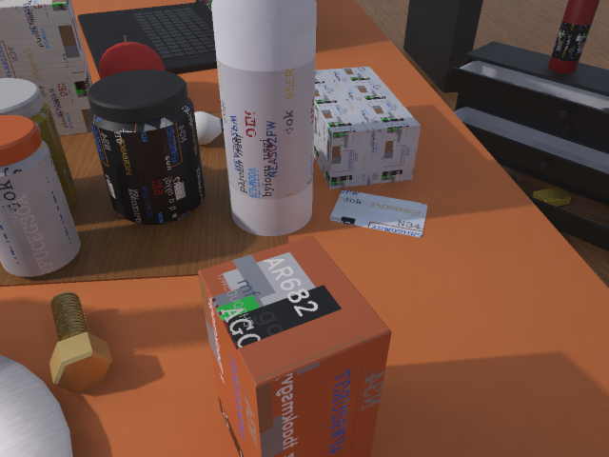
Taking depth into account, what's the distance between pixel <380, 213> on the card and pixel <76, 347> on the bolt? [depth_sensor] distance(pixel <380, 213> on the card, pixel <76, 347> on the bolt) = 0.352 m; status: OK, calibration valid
0.352 m.
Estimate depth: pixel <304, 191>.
0.545 m.
